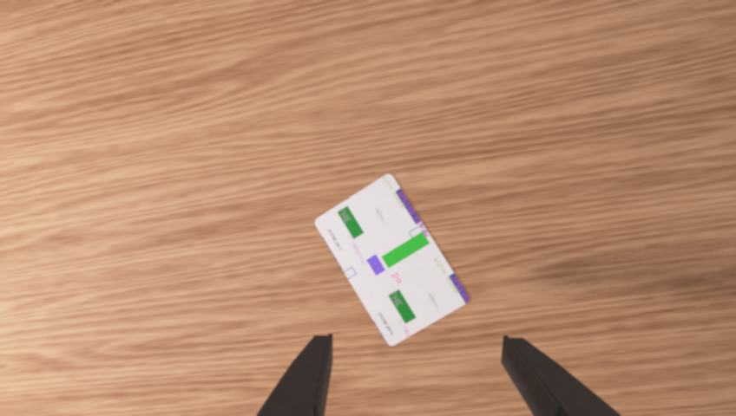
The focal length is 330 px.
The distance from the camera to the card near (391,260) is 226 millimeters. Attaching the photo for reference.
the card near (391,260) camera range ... 226 millimeters.
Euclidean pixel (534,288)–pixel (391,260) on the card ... 94 millimeters.
